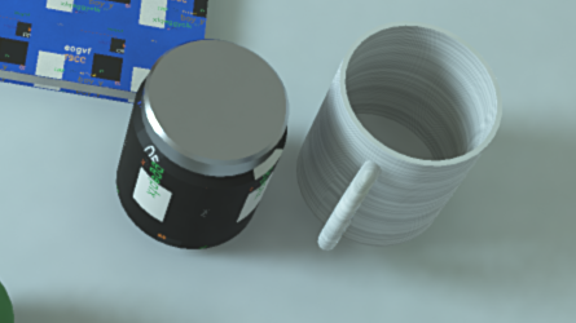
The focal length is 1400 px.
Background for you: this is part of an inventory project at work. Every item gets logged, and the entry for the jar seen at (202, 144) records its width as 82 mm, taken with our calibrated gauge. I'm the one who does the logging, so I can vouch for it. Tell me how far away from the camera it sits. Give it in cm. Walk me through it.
Physical span ~ 8.2 cm (as stated)
Edge pixels: (128, 125), (276, 162)
Span in pixels = sqrt((276 - 128)**2 + (162 - 125)**2) = 153 px
Distance = focal length * physical span / span in pixels = 1400 * 8.2 / 153 = 75.0 cm
